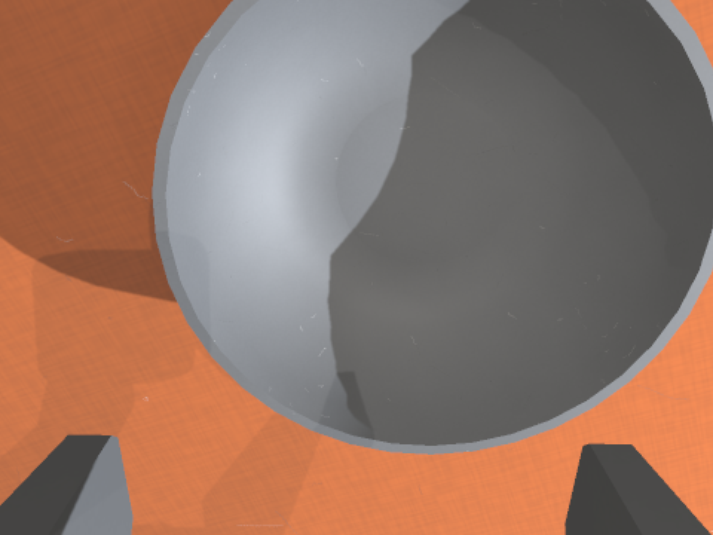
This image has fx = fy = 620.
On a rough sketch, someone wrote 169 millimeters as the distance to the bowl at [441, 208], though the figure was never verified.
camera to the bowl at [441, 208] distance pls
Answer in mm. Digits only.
176
